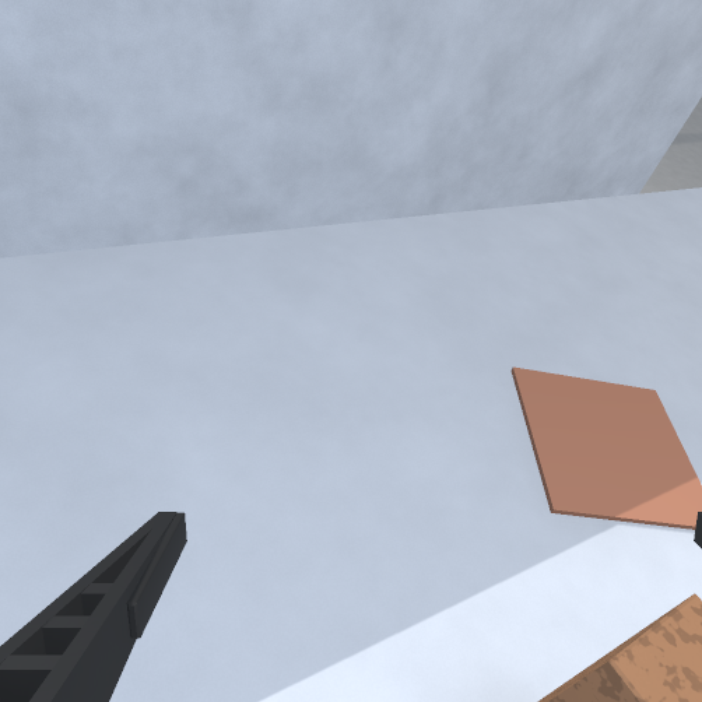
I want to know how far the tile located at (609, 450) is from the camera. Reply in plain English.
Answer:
Around 33.1cm.
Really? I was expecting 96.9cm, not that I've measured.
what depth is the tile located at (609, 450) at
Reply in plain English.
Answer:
Estimated at 33.1cm.
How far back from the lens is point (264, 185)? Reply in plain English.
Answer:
About 50.3cm from the camera.
